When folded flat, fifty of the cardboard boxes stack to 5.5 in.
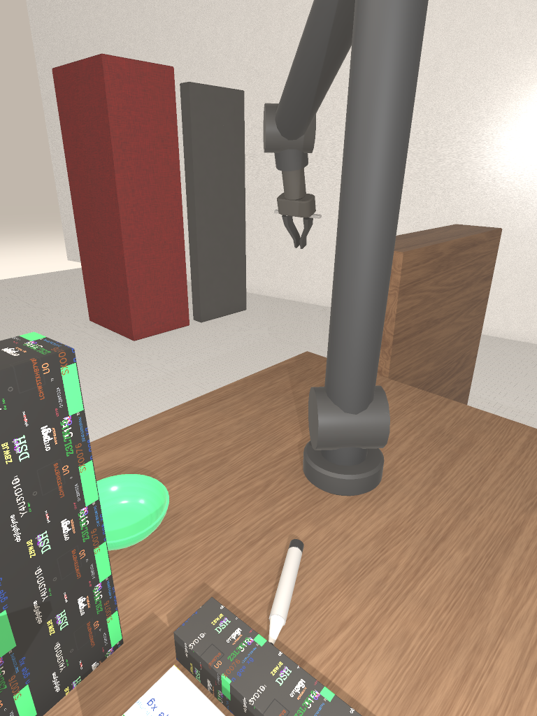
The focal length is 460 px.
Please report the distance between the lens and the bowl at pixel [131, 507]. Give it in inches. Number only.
23.5
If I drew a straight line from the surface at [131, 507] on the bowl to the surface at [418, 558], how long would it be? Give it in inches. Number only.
14.2
